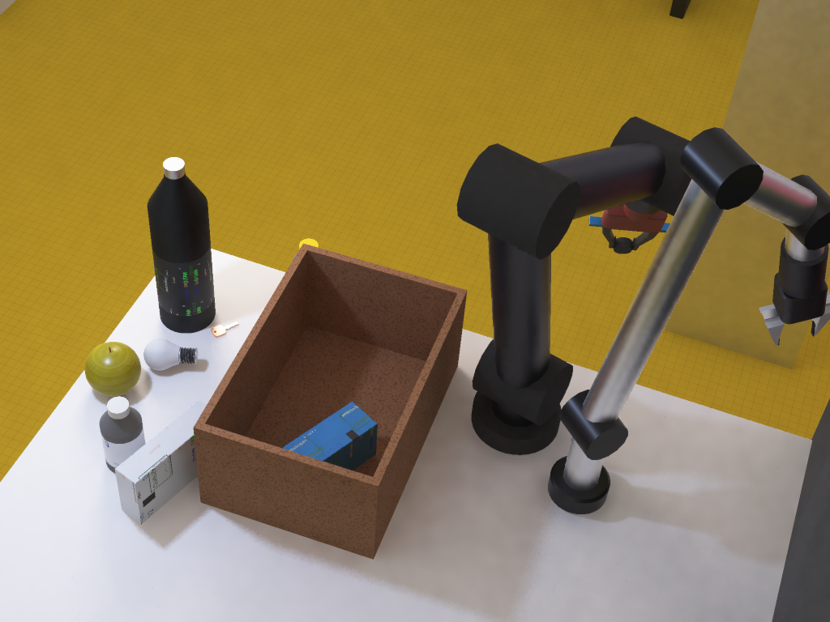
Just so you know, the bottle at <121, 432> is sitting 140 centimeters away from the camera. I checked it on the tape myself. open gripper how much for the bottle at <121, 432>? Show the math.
Distance = 140.0 cm (your figure)
Edges: (101, 437), (142, 429)
Size in pixels = √((142 − 101)² + (437 − 429)²) = 42 px
Focal length ≈ 1340 px
Real size = distance × size in pixels / focal length = 140.0 × 42 / 1340 = 4.4 cm
